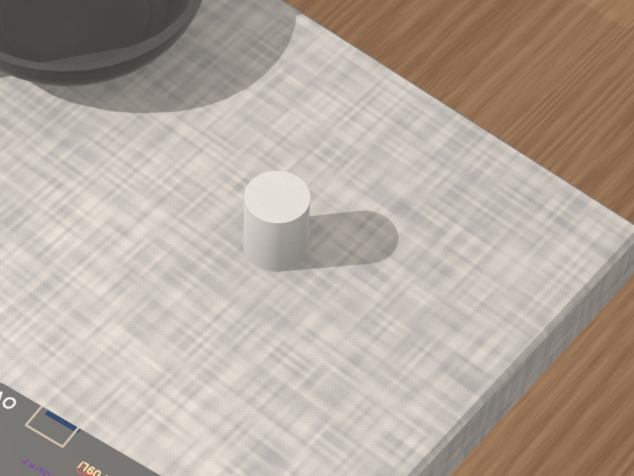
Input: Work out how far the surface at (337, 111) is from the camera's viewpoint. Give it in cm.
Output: Approximately 73.6 centimetres.
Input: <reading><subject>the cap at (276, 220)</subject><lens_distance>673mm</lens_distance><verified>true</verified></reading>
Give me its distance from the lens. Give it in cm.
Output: 67.3 centimetres.
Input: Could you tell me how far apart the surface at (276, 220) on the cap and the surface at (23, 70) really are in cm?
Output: Approximately 10.6 centimetres.
